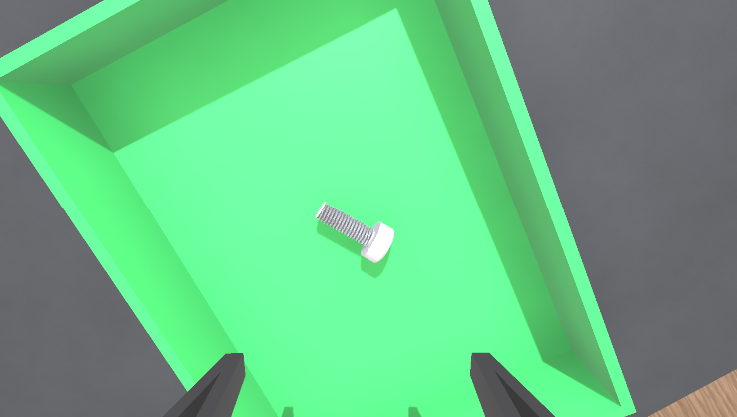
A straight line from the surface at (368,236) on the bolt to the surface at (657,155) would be 5.9 inches long.
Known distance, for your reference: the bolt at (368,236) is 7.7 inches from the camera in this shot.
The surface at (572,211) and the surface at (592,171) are 0.9 inches apart.
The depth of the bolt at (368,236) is 7.7 inches.
